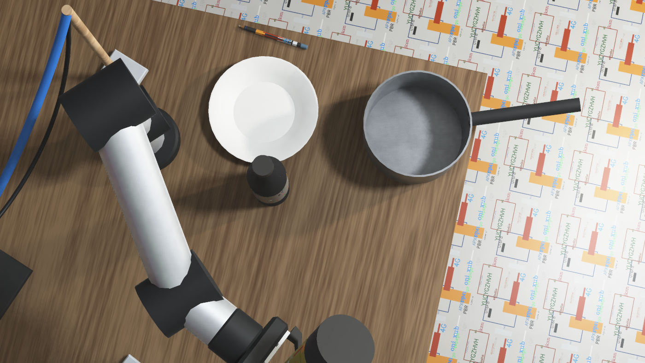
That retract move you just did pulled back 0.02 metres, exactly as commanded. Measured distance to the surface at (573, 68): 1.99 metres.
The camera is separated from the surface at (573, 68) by 1.99 metres.
